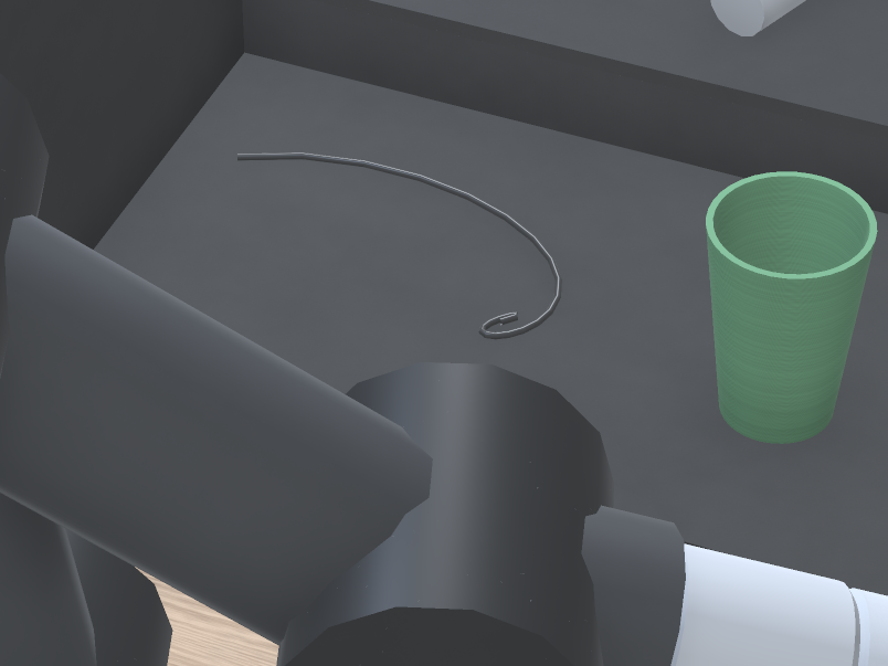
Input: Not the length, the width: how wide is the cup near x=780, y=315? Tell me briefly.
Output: roughly 0.06 metres
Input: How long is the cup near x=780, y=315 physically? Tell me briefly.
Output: My estimate is 0.12 metres.
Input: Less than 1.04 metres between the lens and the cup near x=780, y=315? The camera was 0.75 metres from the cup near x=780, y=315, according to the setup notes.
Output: Yes
